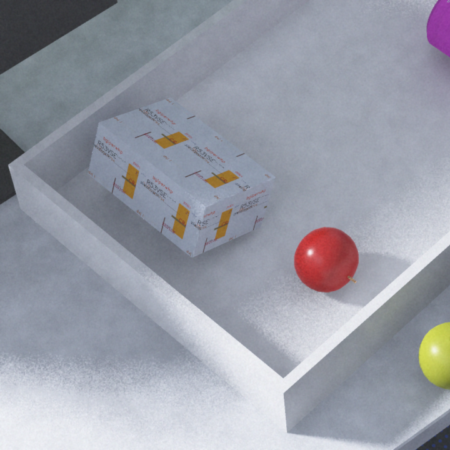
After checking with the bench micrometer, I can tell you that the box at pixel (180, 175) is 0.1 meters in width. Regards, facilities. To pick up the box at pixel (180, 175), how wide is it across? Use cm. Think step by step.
Physical span = 10.0 cm (as stated)
So the width is 10.0 cm.
